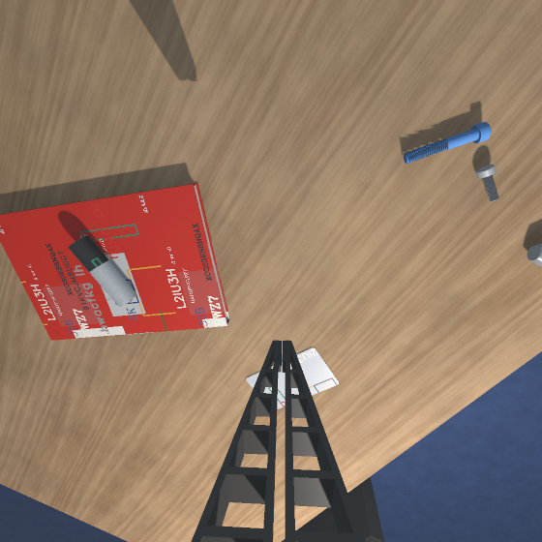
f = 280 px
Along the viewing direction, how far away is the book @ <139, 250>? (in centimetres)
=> About 24.8cm from the camera.
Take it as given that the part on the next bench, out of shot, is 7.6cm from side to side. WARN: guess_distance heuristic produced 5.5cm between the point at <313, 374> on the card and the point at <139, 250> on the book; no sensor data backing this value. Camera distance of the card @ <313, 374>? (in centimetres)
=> It's 29.4cm away.
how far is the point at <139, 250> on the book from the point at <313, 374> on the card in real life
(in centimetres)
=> I get 20.9cm.
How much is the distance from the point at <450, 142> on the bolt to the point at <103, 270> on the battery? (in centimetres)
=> roughly 28.7cm
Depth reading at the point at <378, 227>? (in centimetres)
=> About 23.2cm from the camera.
